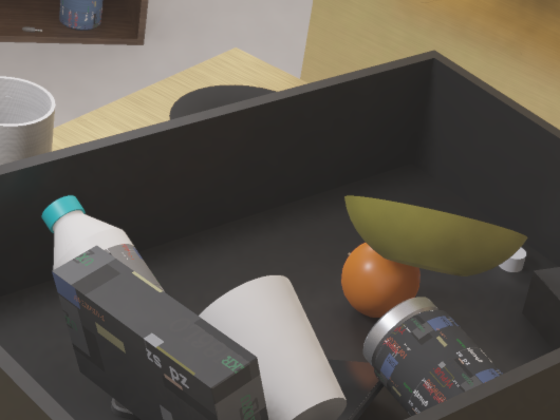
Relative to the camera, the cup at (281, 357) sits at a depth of 111.6 cm.
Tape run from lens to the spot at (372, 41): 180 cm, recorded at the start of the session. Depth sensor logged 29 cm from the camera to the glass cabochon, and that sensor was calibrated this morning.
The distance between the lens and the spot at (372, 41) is 180 cm.
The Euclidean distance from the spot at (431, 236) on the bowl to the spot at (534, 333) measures 19.6 cm.
